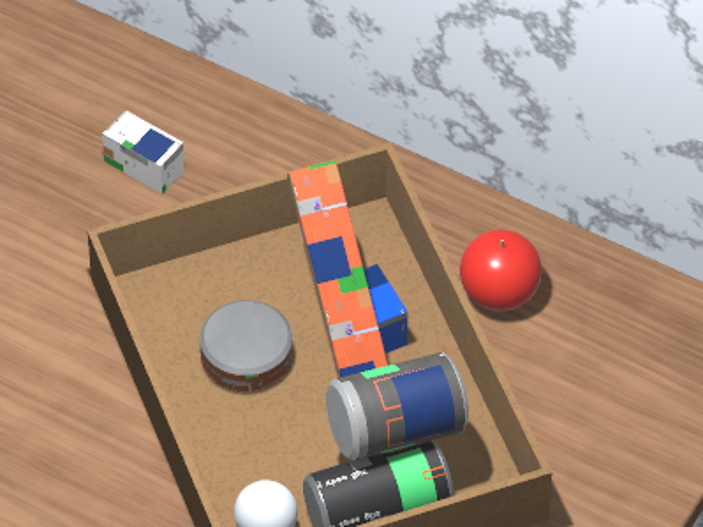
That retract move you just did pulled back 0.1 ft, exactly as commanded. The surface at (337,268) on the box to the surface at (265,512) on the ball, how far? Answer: ~0.8 ft
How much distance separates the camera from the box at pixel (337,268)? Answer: ~11.9 ft
